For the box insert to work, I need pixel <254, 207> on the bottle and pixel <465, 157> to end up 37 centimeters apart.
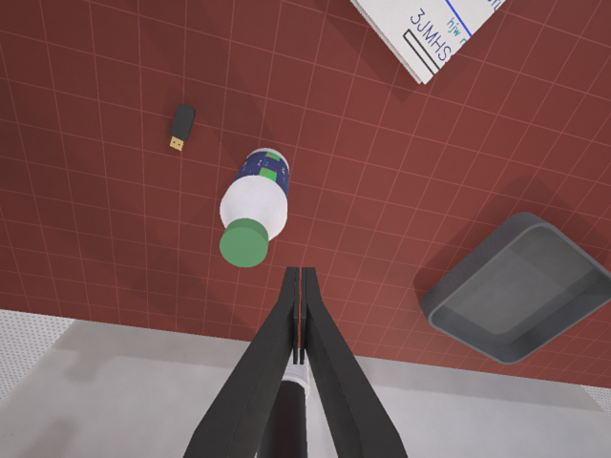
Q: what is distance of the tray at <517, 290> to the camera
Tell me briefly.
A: Somewhere near 42.5 centimeters.
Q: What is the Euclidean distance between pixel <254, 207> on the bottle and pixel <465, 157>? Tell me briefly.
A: Looks like 26.8 centimeters.
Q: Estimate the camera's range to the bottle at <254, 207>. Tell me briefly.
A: 19.5 centimeters or so.
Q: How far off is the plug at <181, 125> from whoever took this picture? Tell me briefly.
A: Its depth is about 29.1 centimeters.
